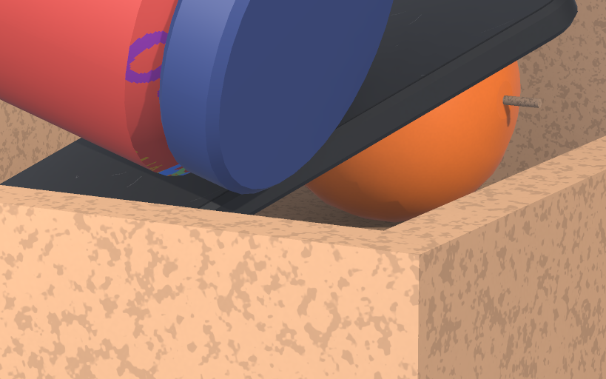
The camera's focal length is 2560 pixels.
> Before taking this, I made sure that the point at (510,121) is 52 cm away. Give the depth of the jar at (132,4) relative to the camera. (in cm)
39
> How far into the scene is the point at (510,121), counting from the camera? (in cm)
52
